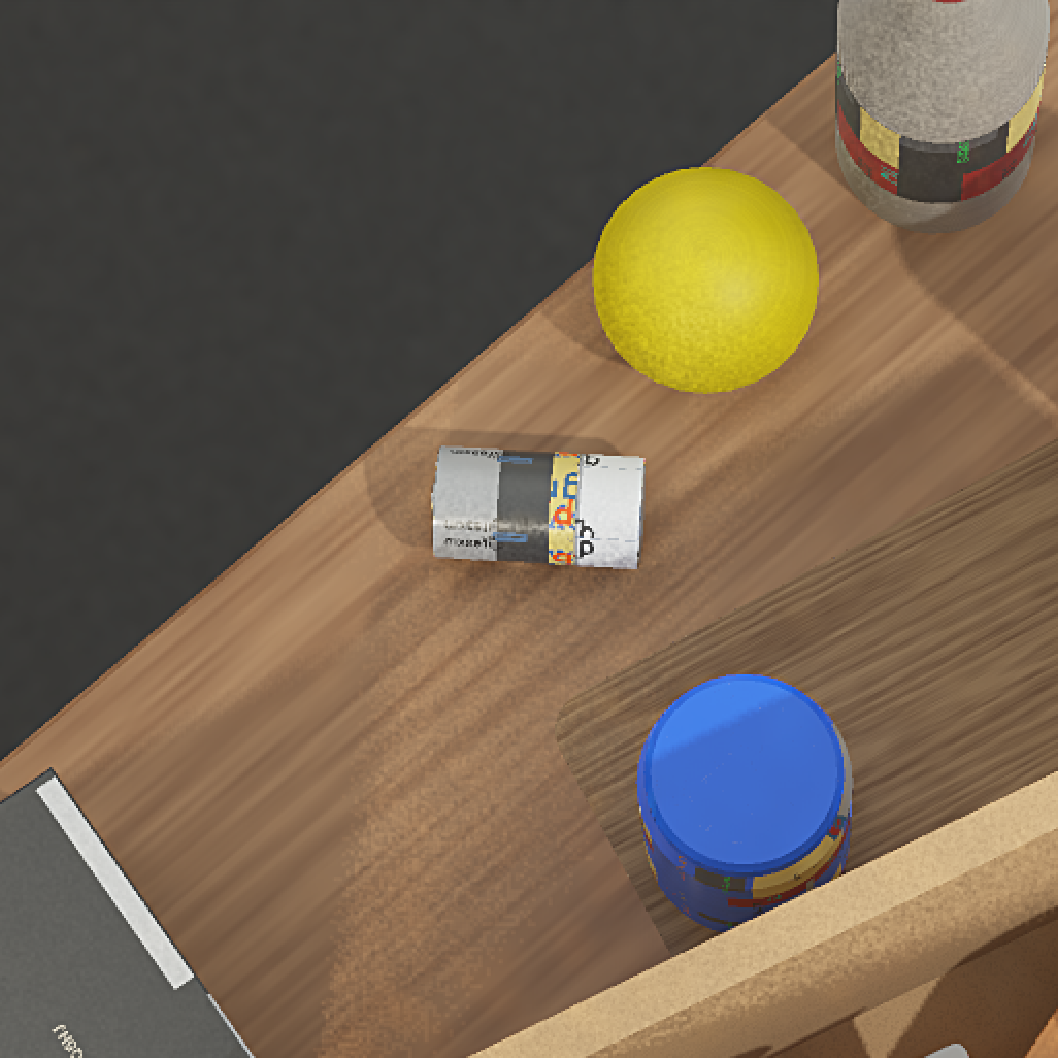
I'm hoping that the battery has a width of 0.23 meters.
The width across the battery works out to 0.03 meters.
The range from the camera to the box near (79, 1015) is 1.95 meters.
